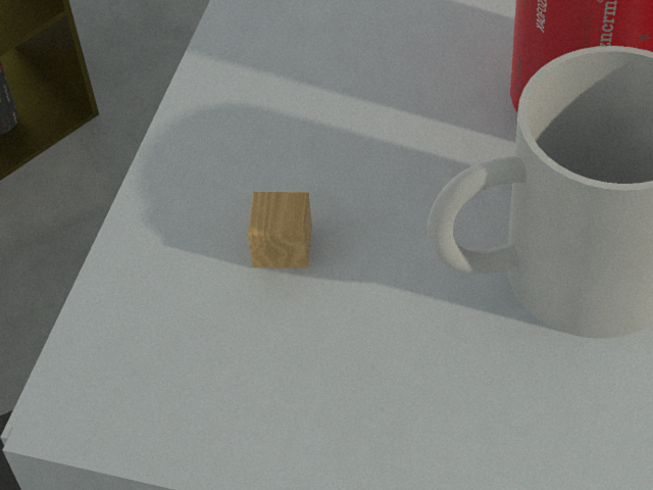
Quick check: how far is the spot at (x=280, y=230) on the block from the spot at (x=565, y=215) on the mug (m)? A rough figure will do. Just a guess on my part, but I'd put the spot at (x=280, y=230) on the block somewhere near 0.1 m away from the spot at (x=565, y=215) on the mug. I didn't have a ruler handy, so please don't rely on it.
0.13 m
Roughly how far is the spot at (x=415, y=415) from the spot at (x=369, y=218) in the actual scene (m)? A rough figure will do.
0.1 m
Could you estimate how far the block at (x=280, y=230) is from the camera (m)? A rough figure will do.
0.57 m
